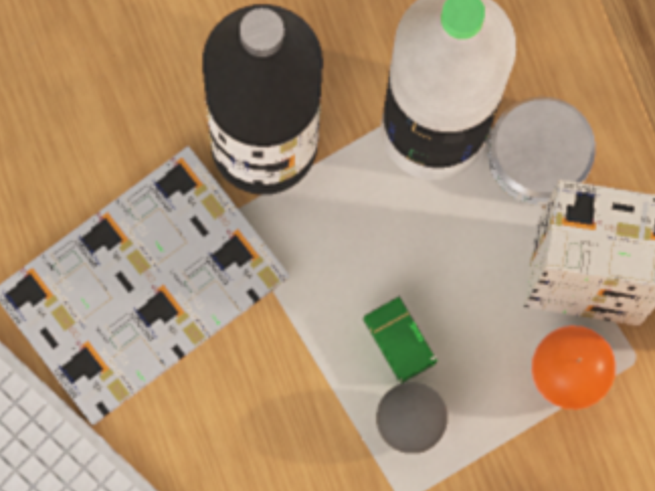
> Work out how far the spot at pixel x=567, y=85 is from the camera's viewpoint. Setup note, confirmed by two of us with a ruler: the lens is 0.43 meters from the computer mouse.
1.93 meters
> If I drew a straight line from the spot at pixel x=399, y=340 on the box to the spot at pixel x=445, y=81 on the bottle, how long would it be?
0.27 meters
